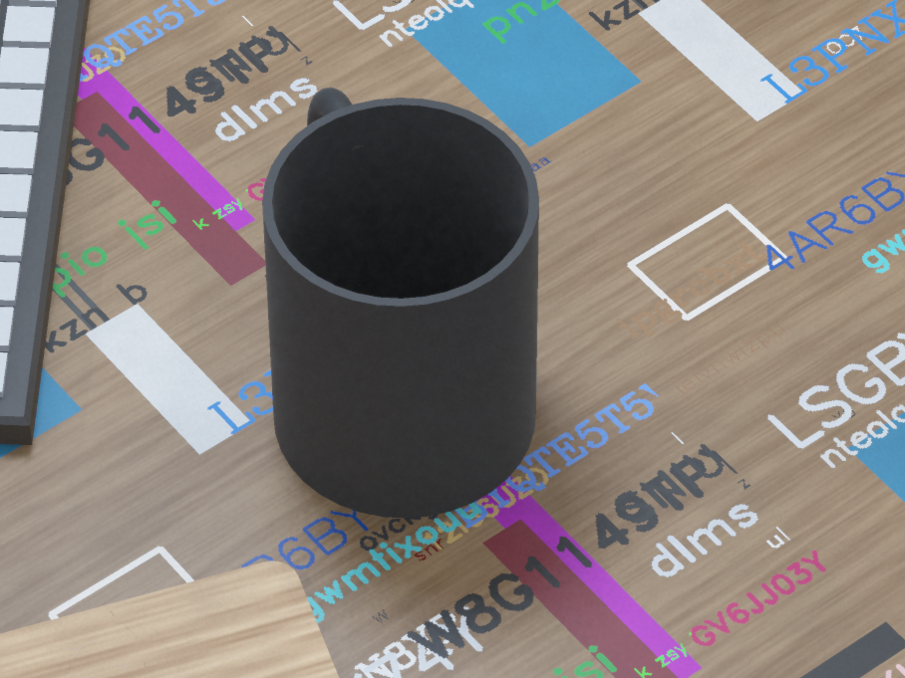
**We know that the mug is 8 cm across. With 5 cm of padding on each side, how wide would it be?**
18 cm

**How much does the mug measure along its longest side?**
about 13 cm

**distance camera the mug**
about 143 cm

